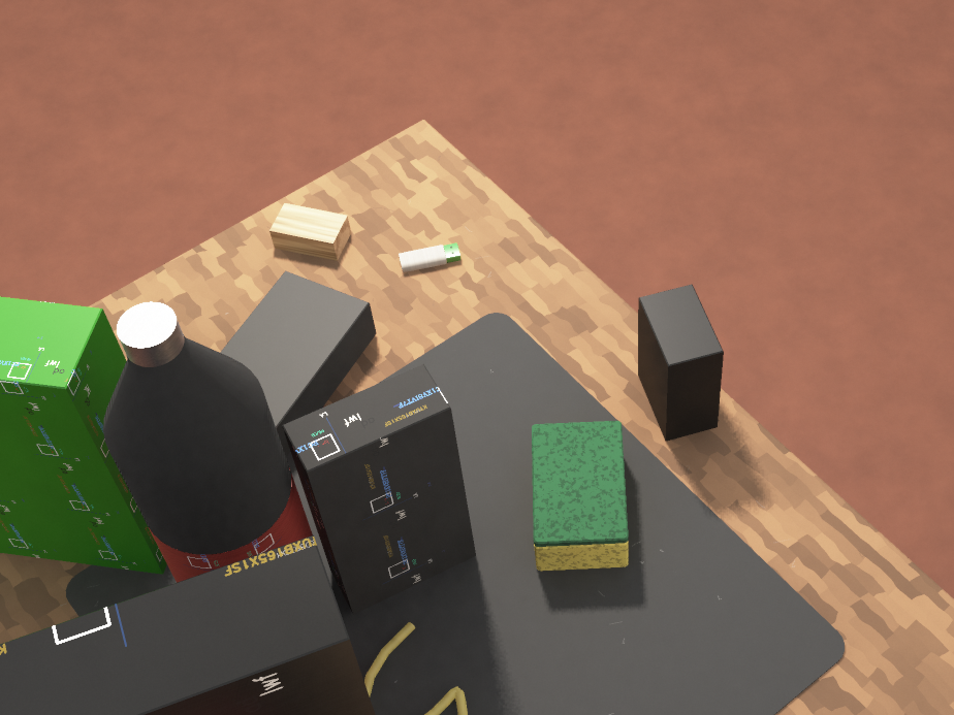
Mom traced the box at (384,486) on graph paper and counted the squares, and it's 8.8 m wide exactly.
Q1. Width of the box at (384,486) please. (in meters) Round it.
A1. I think there's been a mix-up: it looks like 0.1 m, not 8.8 m.

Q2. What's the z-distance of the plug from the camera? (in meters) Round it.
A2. ~1.18 m

